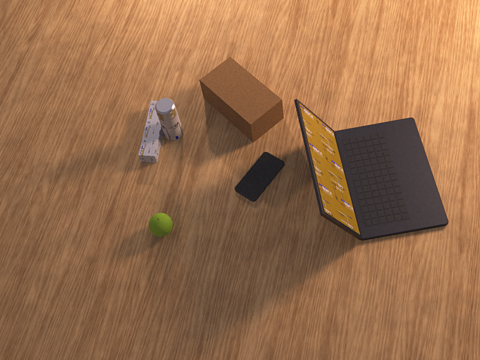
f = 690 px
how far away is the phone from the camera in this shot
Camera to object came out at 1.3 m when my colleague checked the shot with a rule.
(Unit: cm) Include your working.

Distance ≈ 130.0 cm (your figure)
No estimate is needed, so the answer is 130.0 cm.
